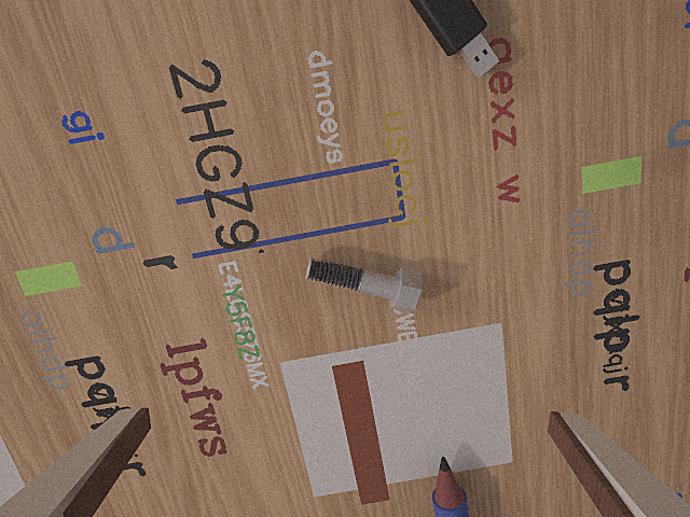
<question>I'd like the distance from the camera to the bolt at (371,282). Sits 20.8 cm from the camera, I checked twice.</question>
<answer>20.8 cm</answer>
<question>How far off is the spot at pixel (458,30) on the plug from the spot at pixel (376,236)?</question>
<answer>approximately 9.2 cm</answer>
